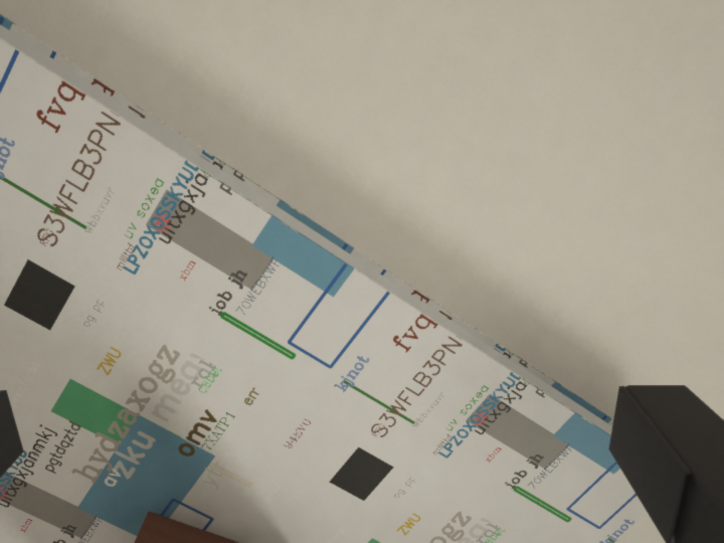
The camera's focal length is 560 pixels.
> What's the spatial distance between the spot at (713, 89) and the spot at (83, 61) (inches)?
I'd say 5 inches.
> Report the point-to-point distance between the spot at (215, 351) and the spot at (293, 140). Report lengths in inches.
It comes to 1.9 inches.
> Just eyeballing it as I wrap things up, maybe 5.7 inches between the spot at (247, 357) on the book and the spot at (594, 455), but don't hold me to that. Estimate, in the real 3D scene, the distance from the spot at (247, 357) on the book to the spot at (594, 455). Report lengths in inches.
Around 3.2 inches.
